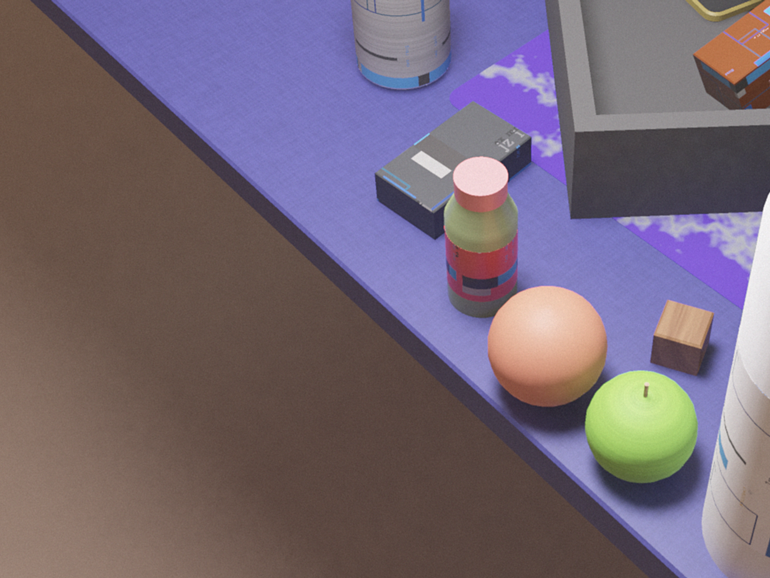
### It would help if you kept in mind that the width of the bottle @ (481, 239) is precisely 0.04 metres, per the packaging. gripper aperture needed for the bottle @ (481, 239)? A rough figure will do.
0.04 metres wide.

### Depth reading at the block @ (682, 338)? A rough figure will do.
It's 0.79 metres away.

